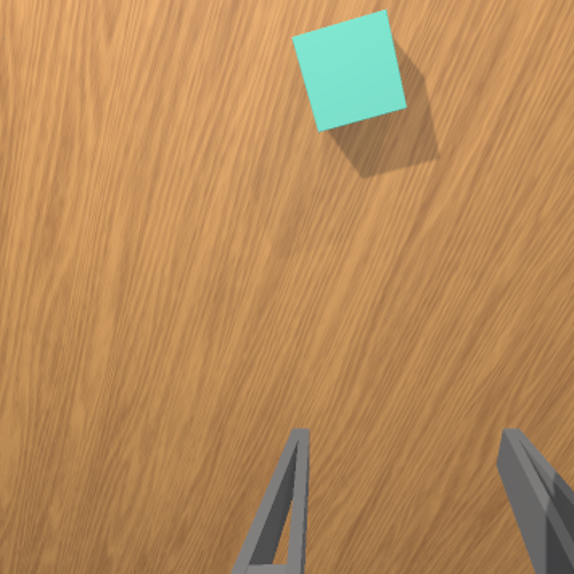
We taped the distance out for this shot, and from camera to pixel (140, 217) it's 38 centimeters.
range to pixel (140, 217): 38 centimeters.
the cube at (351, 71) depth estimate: 26.1 centimeters.
